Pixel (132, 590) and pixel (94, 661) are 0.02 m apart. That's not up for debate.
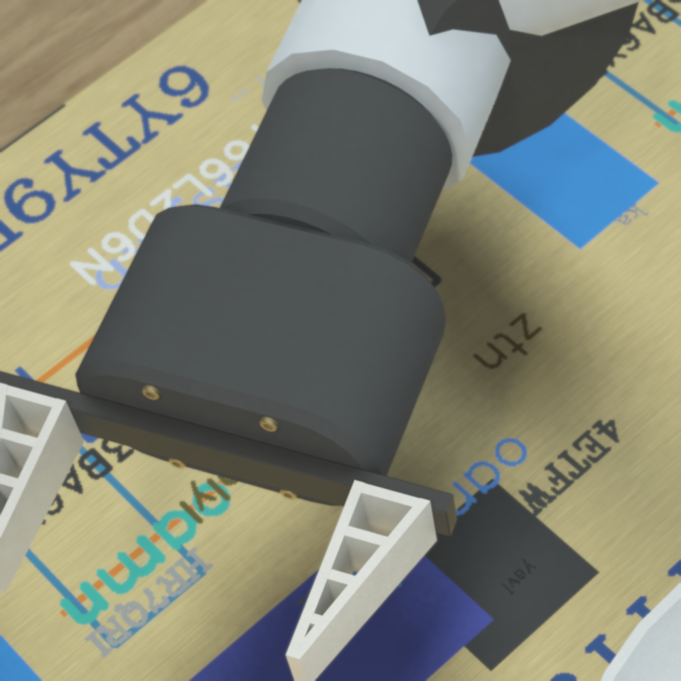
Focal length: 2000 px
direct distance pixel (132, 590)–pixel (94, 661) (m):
0.02
